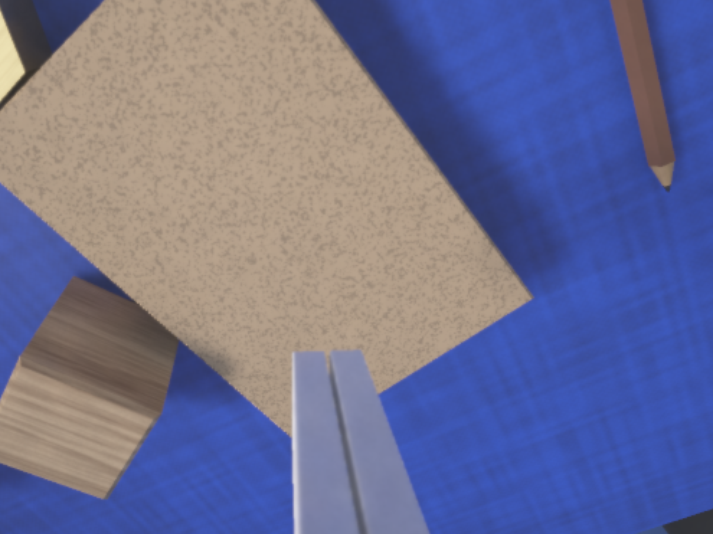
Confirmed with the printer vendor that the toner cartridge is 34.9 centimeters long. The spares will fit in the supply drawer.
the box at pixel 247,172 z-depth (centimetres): 12.7
